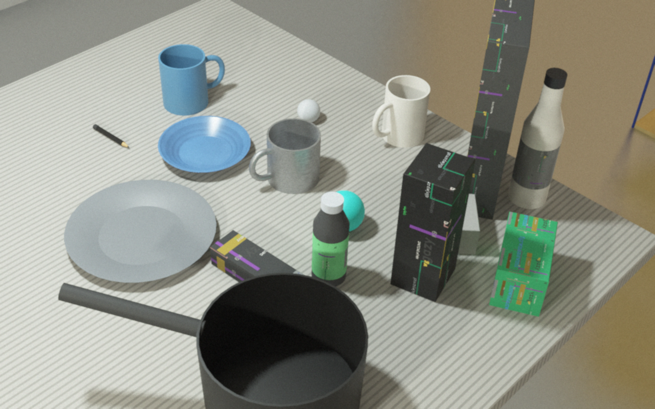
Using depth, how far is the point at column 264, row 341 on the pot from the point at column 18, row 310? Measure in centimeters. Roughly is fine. 34 cm.
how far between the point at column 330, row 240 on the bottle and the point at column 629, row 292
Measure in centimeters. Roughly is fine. 157 cm.
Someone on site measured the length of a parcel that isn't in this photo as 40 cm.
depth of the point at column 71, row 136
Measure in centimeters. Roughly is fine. 149 cm.
